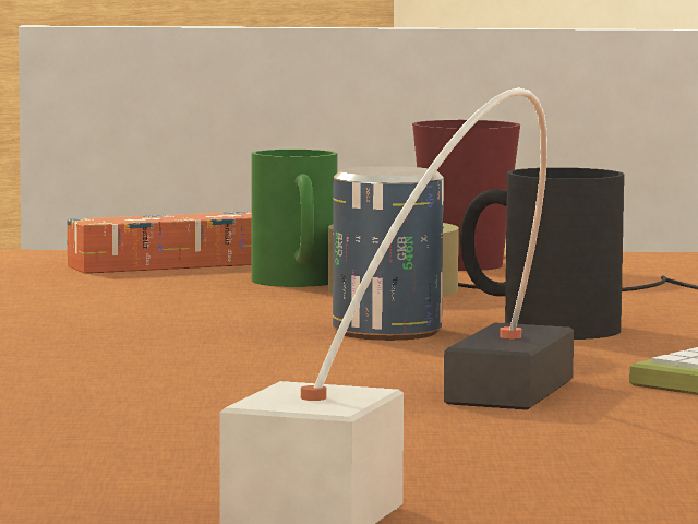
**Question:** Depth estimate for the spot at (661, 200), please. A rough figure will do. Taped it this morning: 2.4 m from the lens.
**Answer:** 2.4 m.

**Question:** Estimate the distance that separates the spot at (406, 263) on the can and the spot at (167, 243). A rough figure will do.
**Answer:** Straight line: 0.4 m.

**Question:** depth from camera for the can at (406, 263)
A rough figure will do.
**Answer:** The camera is 1.7 m from the can at (406, 263).

